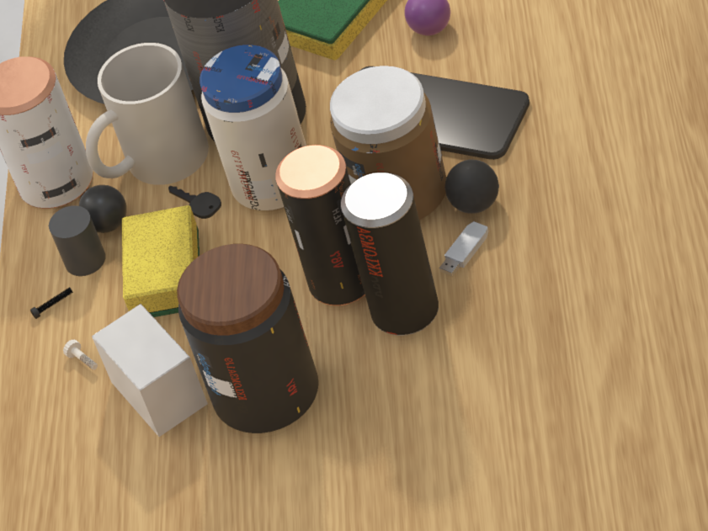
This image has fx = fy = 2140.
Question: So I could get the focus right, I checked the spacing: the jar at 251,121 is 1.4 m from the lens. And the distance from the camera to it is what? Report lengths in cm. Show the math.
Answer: Depth ≈ 140.0 cm (given)
No estimate is needed, so the answer is 140.0 cm.
